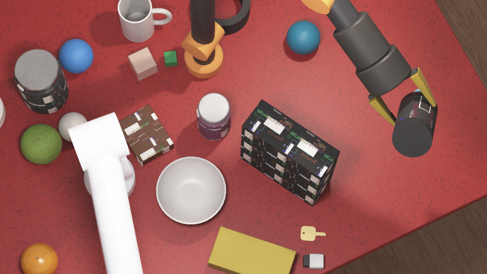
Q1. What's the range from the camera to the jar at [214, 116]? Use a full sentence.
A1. The jar at [214, 116] sits 2.25 metres from the camera.

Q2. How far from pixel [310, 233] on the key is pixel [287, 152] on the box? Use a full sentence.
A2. From pixel [287, 152] on the box to pixel [310, 233] on the key it is 0.23 metres.

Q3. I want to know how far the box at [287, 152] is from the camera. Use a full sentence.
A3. The box at [287, 152] has a depth from the camera of 2.13 metres.

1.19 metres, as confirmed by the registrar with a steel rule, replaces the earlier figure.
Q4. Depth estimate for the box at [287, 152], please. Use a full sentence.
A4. The scene depth at the box at [287, 152] is 1.19 metres.

